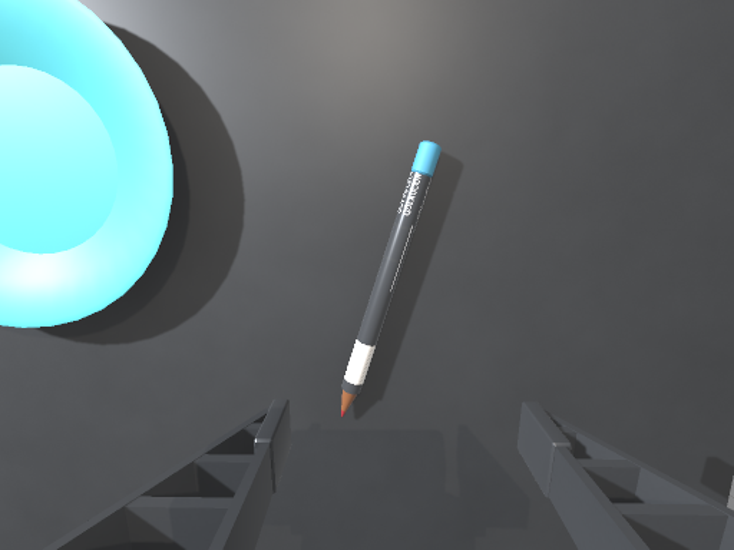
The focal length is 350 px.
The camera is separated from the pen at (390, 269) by 17 centimetres.
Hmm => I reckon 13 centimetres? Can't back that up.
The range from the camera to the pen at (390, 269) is 17 centimetres.
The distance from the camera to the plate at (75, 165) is 17 centimetres.
